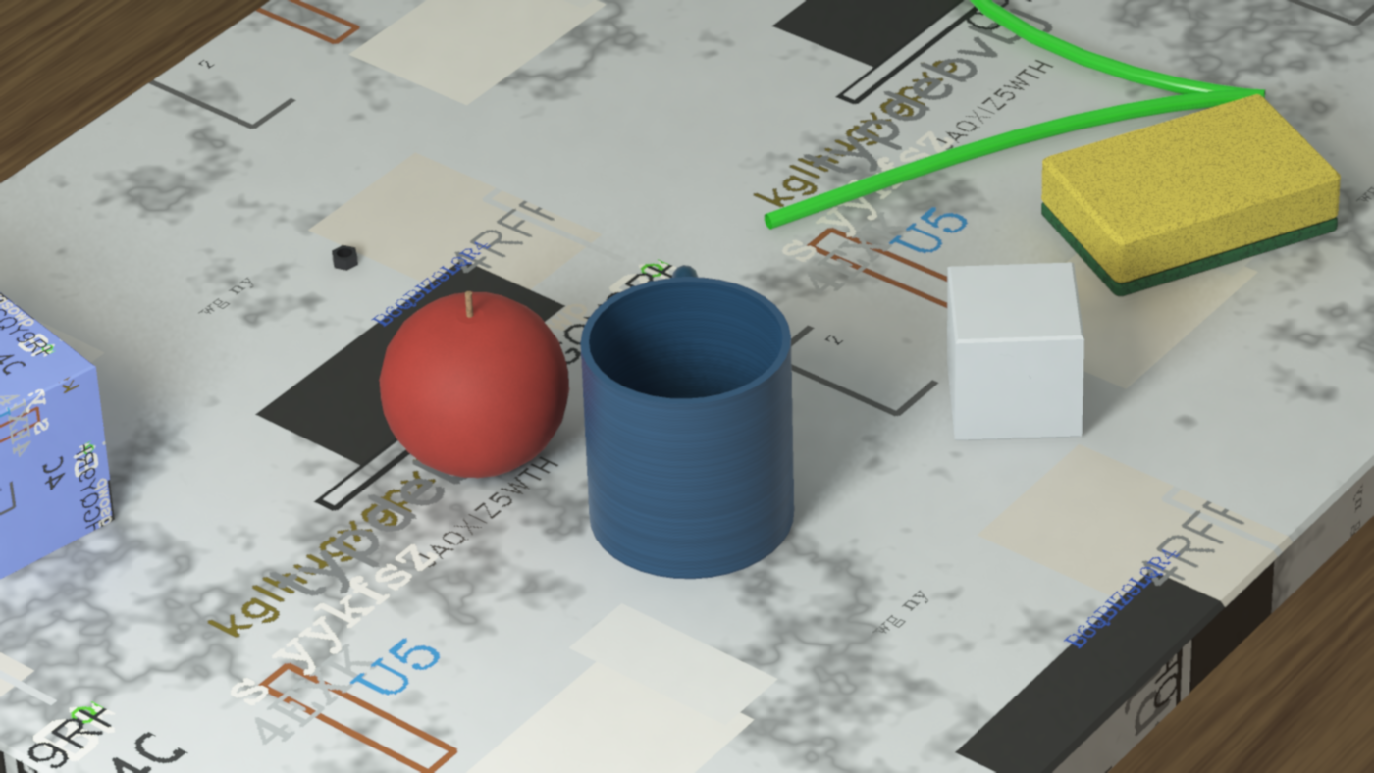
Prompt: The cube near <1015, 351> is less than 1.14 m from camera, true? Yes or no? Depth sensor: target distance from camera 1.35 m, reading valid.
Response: no

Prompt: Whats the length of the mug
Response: roughly 0.09 m

